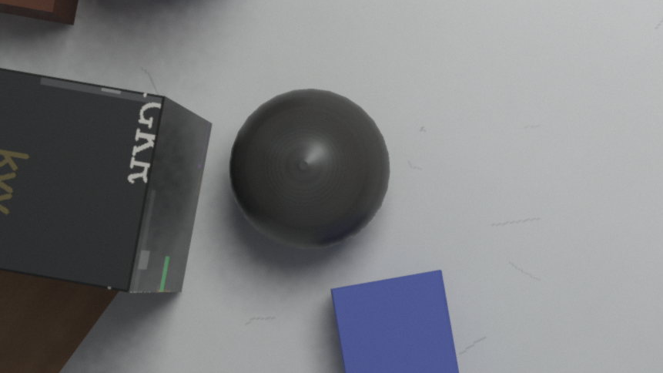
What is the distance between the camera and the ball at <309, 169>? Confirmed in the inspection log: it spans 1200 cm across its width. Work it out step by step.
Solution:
1200 cm can't be right, so I'll go by the picture.
Physical span: about 5.5 cm
Edge pixels: (230, 157), (388, 180)
Apparent span = sqrt((388 - 230)^2 + (180 - 157)^2) = 160 px
Focal length: about 2540 px
Depth = focal length * physical span / apparent span = 2540 * 5.5 / 160 = 87.3 cm
